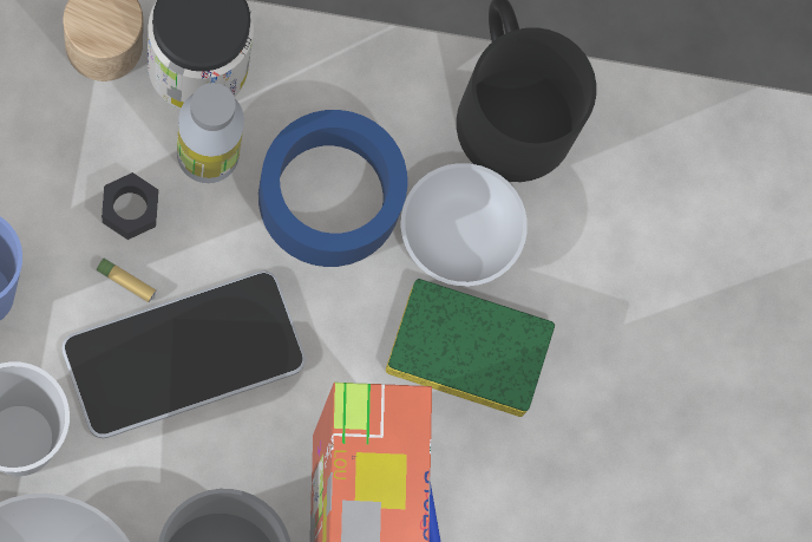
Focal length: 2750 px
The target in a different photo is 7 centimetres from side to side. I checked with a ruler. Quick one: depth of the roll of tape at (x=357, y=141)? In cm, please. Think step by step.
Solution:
True span ~ 10.0 cm
Endpoints: (263, 165), (400, 211)
Apparent span = sqrt((400 - 263)**2 + (211 - 165)**2) = 145 px
Depth = focal length * true span / apparent span = 2750 * 10.0 / 145 = 189.7 cm
